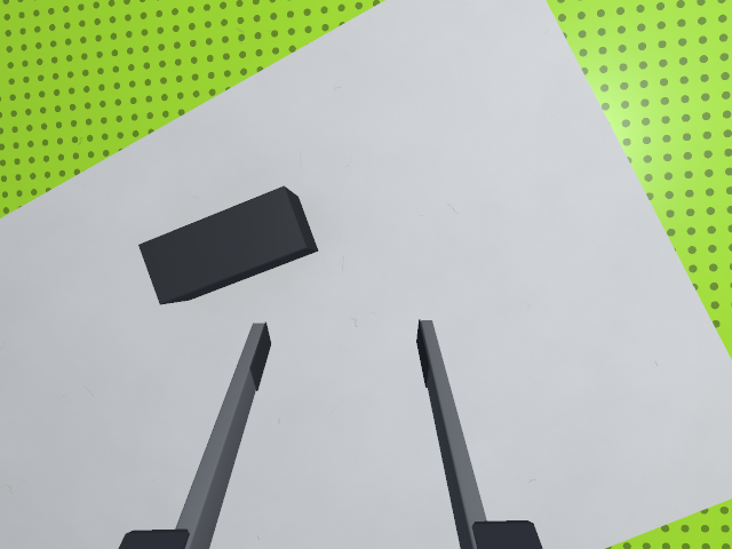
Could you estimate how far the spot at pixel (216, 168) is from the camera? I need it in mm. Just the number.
184

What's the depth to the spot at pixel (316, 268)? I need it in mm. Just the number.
180

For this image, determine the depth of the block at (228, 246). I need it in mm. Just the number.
158

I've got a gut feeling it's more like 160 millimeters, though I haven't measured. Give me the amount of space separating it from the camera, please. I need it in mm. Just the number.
158

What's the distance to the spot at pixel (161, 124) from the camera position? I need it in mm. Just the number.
187

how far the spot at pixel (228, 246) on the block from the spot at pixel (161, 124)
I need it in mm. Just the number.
91

